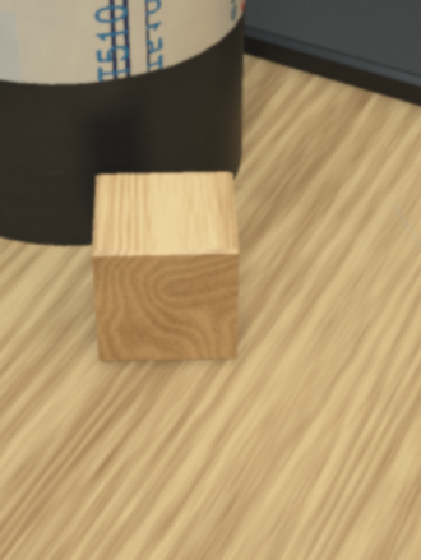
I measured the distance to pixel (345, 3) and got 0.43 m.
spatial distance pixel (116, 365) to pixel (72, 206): 0.05 m
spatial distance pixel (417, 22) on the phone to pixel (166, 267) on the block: 0.16 m
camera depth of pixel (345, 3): 0.43 m
